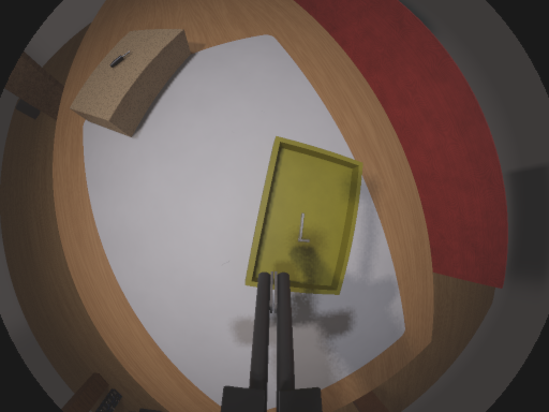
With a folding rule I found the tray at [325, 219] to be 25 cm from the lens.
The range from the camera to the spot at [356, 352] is 25.1 cm.
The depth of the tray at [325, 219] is 25 cm.
